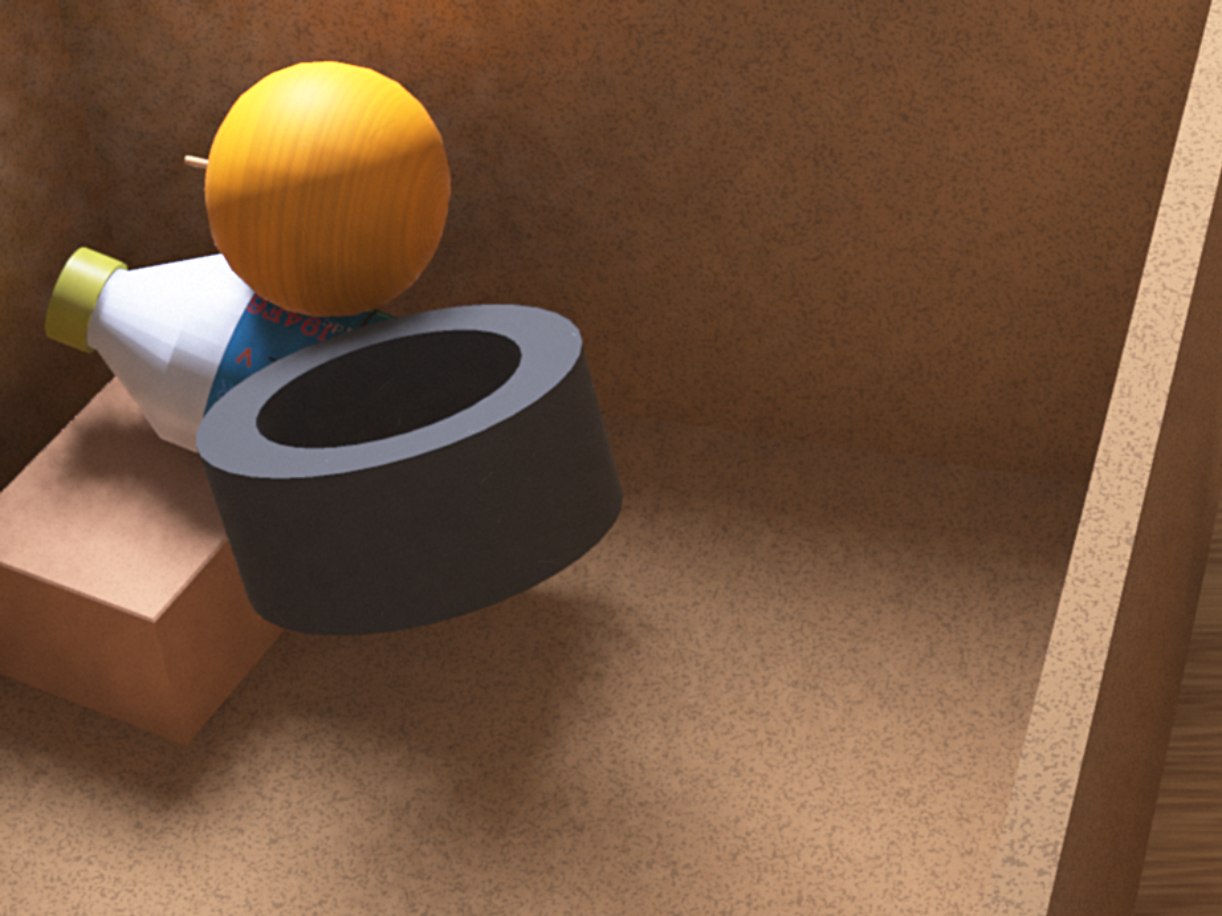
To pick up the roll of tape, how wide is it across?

Approx. 10.7 centimeters

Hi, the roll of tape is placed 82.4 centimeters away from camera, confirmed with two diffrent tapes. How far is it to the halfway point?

41.2 centimeters

